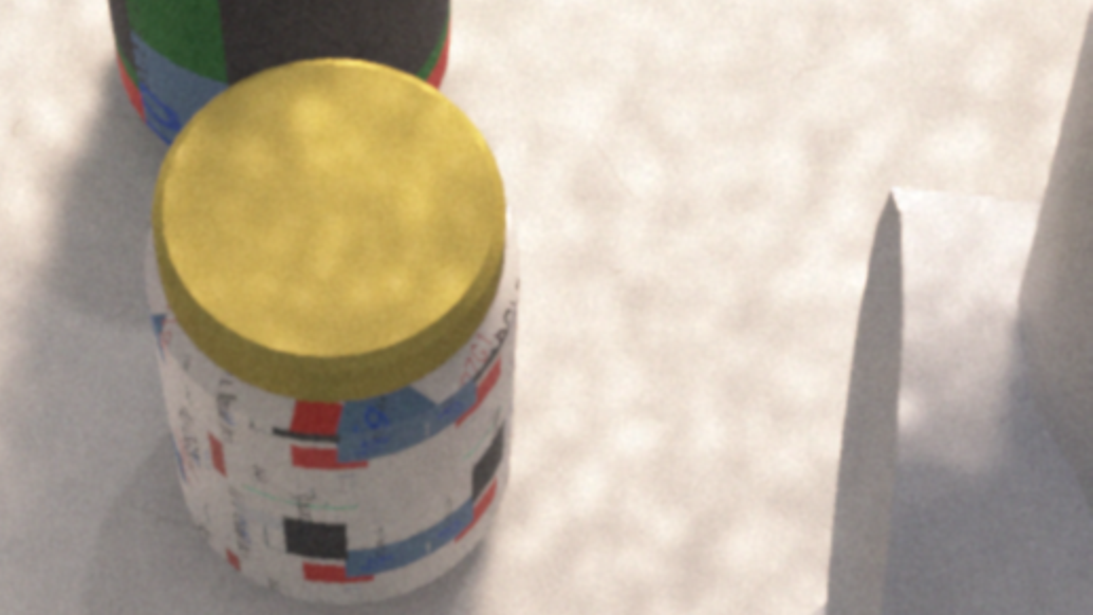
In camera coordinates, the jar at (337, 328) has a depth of 52.2 cm.
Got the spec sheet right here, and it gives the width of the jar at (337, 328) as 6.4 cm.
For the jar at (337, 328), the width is 6.4 cm.
